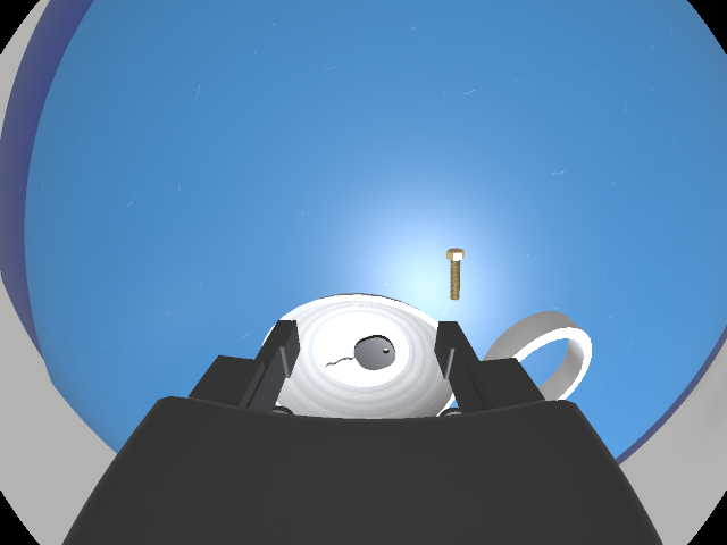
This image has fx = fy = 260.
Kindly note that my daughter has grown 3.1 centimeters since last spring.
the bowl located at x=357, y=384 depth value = 17.9 centimeters.
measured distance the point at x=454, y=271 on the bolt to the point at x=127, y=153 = 24.9 centimeters.
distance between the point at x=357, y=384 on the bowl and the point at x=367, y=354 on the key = 3.2 centimeters.
